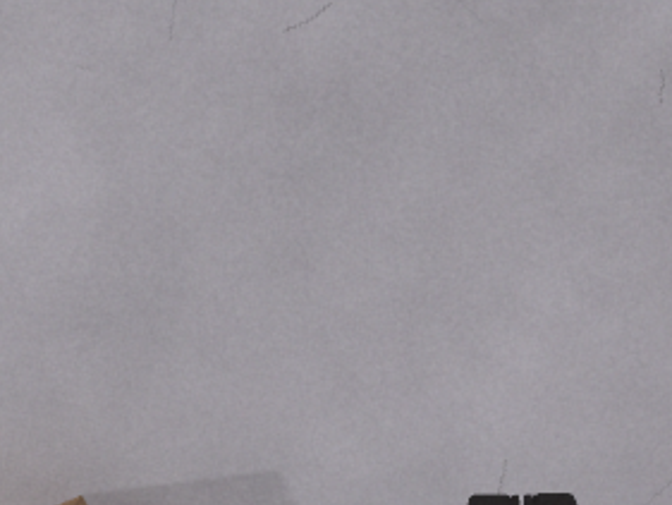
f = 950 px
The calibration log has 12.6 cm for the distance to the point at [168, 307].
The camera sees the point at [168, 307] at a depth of 12.6 cm.
